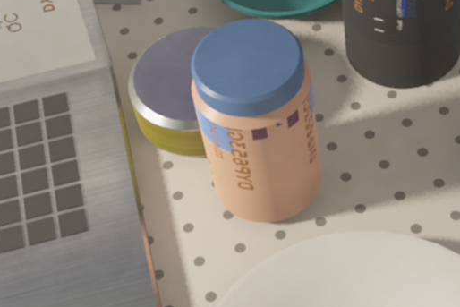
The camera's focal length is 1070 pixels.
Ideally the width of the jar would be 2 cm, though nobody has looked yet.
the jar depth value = 55 cm.
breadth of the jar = 6.1 cm.
